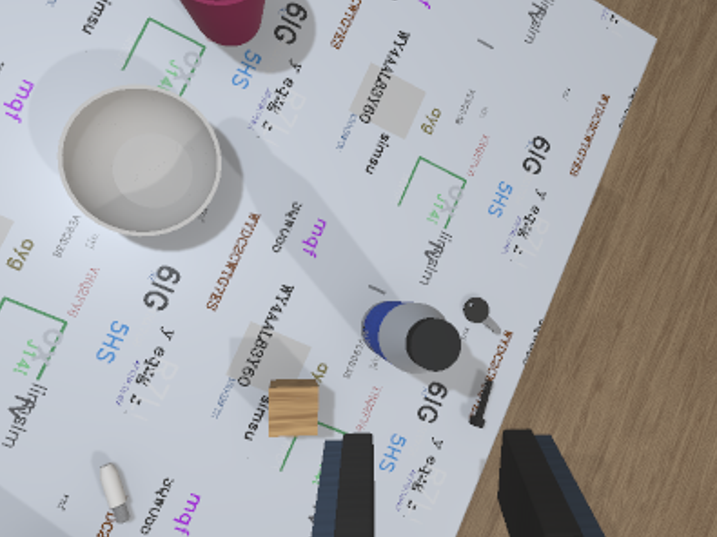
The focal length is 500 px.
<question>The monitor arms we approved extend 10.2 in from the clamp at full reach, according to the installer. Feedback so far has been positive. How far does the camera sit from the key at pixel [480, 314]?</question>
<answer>16.9 in</answer>
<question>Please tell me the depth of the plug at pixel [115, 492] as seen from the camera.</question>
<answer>14.9 in</answer>
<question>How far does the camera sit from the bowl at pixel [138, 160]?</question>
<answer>15.7 in</answer>
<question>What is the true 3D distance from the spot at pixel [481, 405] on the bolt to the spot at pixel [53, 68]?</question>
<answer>16.9 in</answer>
